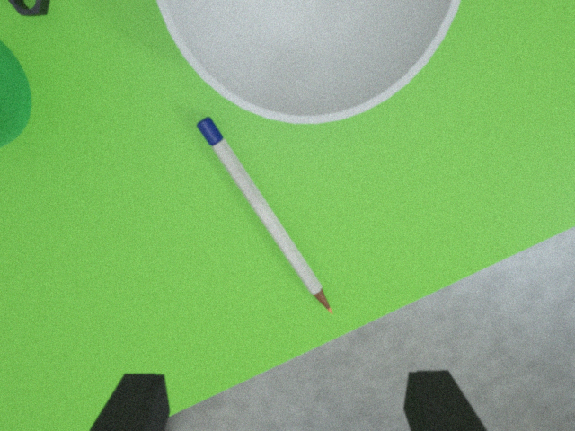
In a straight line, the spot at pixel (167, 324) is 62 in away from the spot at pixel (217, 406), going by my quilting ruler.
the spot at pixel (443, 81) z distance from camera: 8 in.
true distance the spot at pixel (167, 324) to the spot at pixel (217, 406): 62 in.
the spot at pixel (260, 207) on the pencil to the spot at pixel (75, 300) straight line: 6 in.
